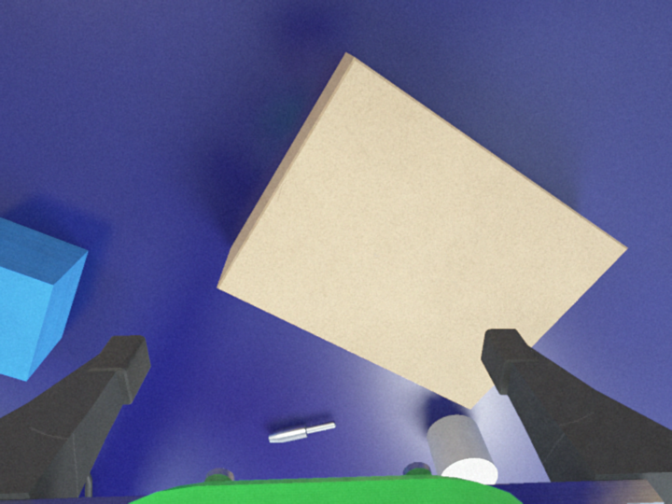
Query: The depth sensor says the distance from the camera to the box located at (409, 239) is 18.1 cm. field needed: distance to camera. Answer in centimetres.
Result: 18.1 cm.
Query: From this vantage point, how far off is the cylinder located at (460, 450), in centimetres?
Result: 25.6 cm.
